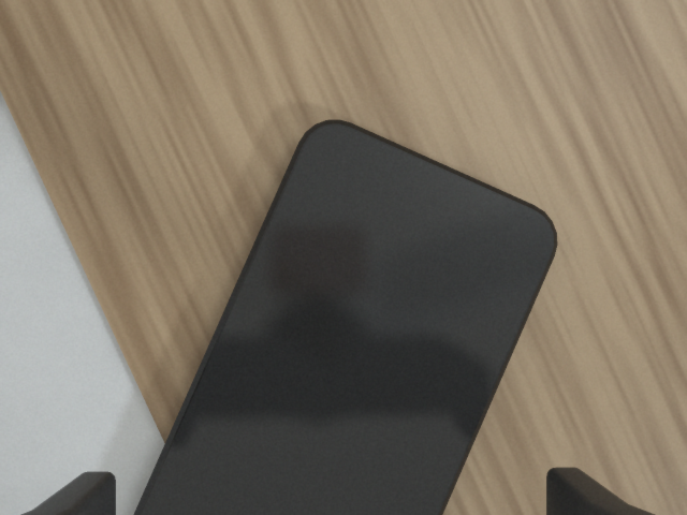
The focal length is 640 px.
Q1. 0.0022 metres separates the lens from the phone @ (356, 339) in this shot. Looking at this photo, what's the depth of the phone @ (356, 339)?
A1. I think there's been a mix-up: it looks like 0.168 metres, not 0.0022 metres.

